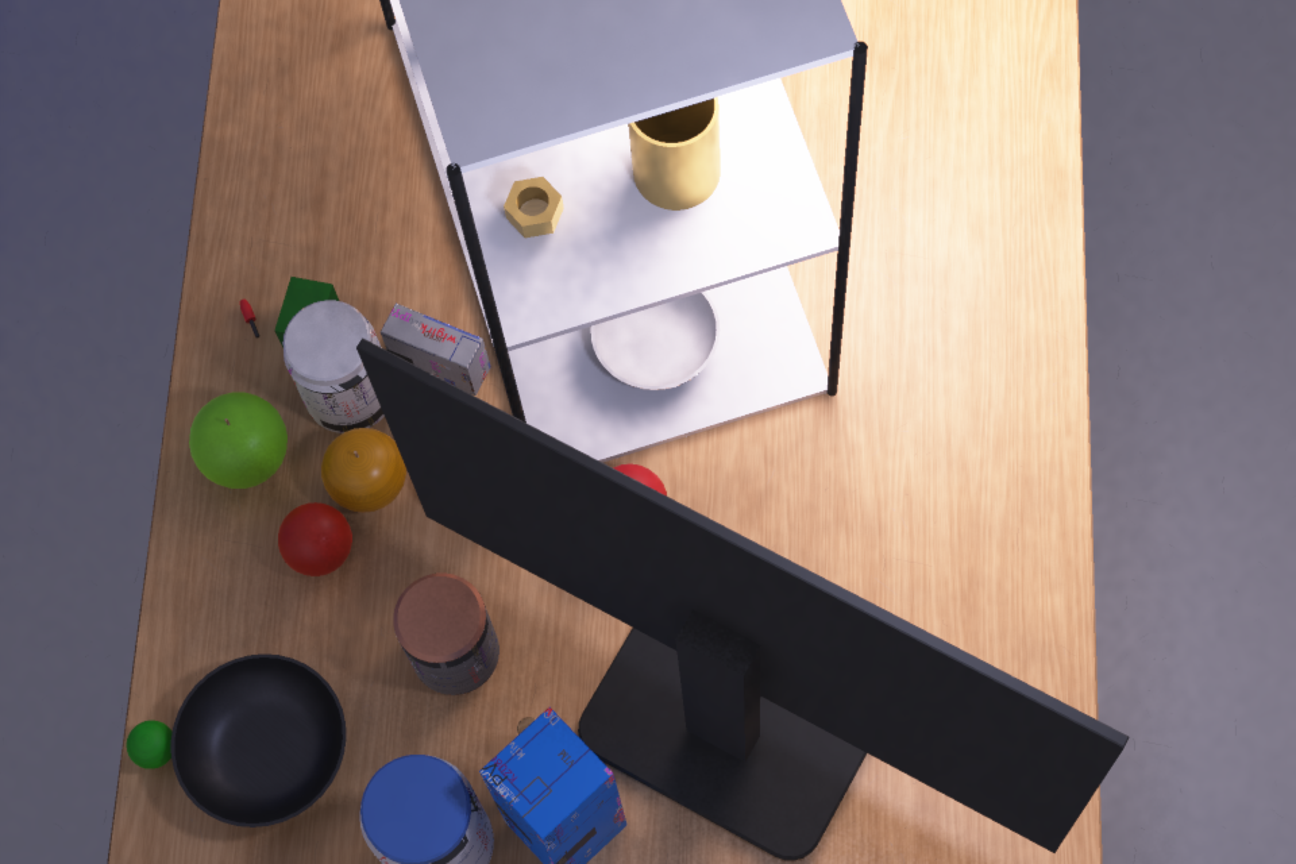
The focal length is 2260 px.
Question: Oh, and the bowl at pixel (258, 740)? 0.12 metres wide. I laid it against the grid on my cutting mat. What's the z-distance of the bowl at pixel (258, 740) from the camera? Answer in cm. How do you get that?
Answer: Physical size = 12.0 cm (your figure)
Edge pixels: (195, 804), (322, 677)
Size in pixels = √((322 − 195)² + (804 − 677)²) = 180 px
Depth = focal length × physical size ÷ size in pixels = 2260 × 12.0 ÷ 180 = 150.7 cm
